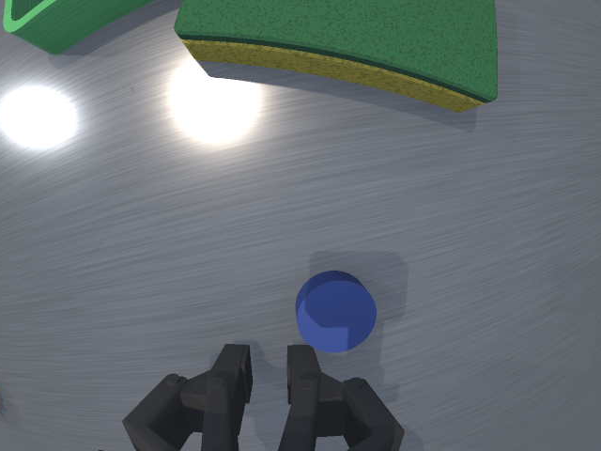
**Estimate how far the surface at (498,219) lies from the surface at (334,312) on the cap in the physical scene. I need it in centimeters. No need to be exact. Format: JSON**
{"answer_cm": 9}

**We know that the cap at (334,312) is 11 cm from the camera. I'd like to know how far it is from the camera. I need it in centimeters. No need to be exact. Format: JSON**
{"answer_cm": 11}

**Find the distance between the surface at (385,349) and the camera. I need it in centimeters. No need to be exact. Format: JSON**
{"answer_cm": 13}

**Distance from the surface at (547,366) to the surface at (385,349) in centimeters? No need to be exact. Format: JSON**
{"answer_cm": 13}

